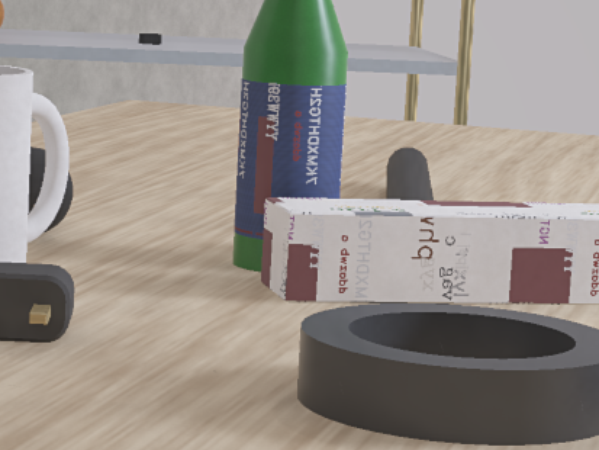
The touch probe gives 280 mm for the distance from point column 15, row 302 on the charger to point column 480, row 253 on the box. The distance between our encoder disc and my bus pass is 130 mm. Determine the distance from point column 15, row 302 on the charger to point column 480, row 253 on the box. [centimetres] 28 centimetres
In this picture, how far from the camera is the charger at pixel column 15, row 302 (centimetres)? 95.4 centimetres
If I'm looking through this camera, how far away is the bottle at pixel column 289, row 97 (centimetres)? 116.4 centimetres
